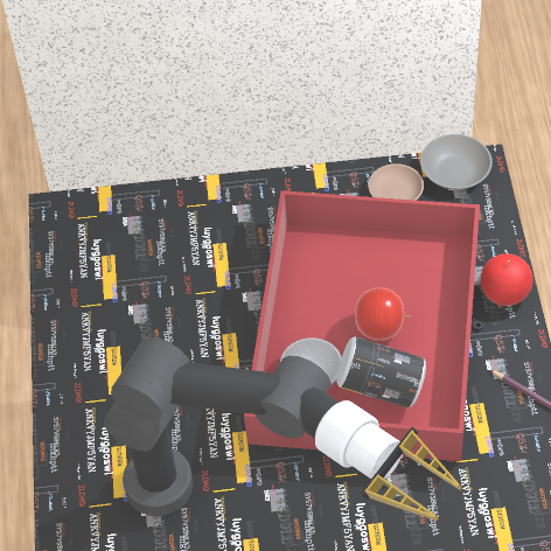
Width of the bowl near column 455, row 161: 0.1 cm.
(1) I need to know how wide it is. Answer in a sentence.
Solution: Roughly 0.1 m. The 0.1 cm figure must have the wrong number or unit.
